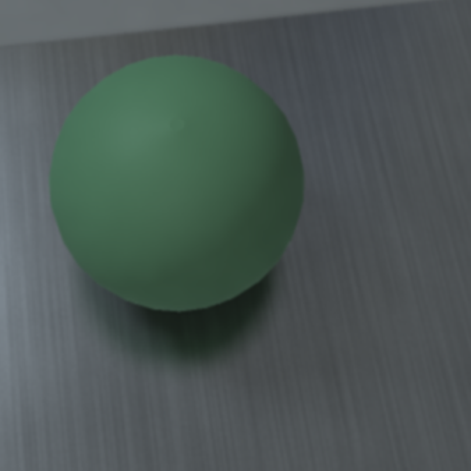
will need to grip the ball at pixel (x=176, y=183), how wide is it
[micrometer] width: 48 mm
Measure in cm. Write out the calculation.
Actual size = 4.8 cm (as stated)
So the width is 4.8 cm.
